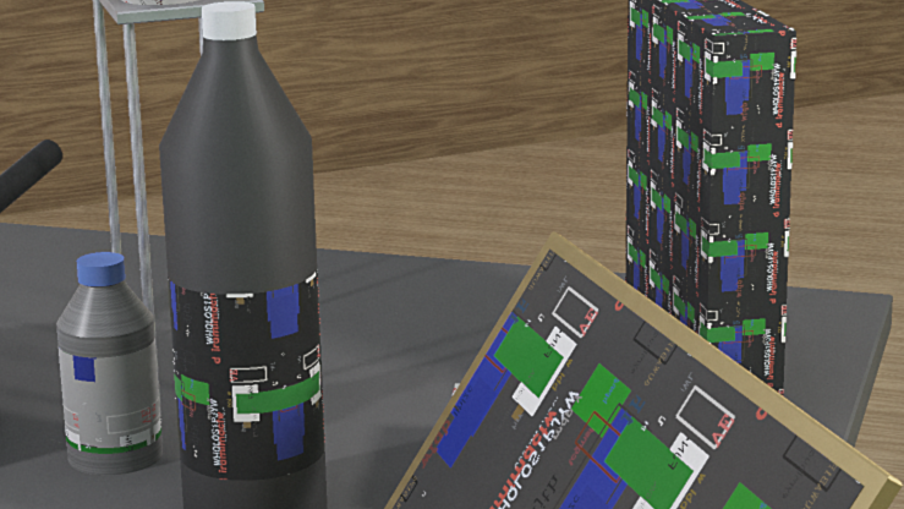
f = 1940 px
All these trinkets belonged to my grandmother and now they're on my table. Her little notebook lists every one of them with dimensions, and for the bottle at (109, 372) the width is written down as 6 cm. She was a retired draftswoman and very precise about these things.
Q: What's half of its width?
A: That comes to 3 cm.
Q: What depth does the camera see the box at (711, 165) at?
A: 118.8 cm from the camera.
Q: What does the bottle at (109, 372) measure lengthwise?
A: 14.2 cm end to end.
